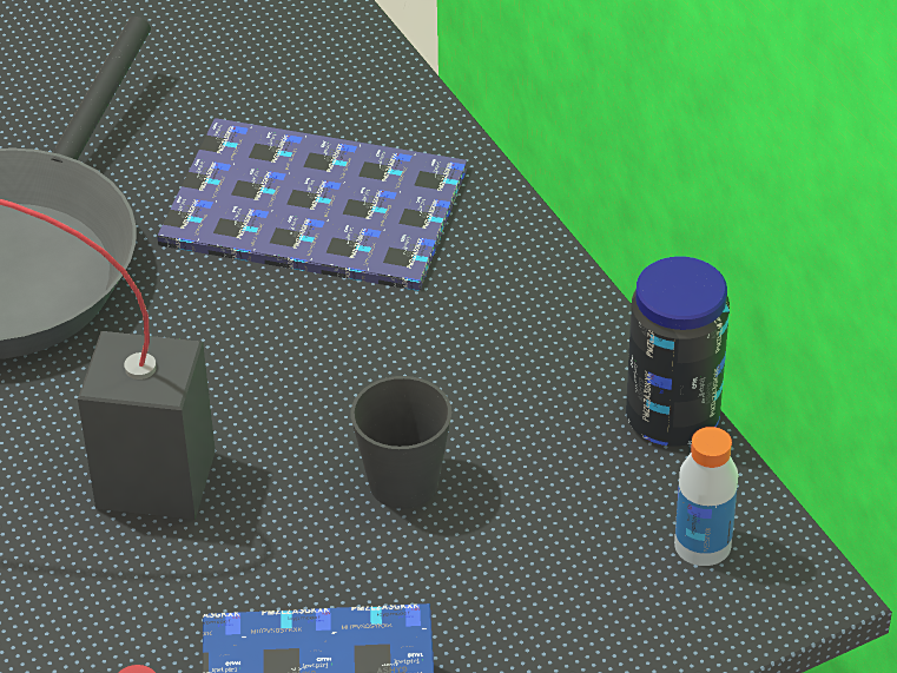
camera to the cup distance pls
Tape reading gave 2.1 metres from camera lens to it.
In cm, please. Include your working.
Distance from the camera ≈ 210.0 cm (as stated)
There's nothing to calculate: the depth is 210.0 cm.
